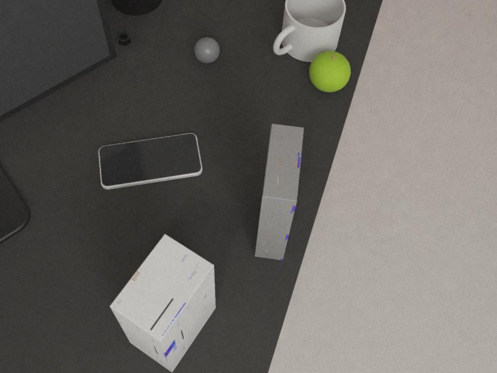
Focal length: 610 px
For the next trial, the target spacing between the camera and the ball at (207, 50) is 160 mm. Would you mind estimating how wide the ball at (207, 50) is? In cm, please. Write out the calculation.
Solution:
Depth ≈ 93.4 cm
Edges: (194, 50), (219, 50)
Size in pixels = 219 - 194 = 25 px
Real size = depth × size in pixels / focal length = 93.4 × 25 / 610 = 3.8 cm
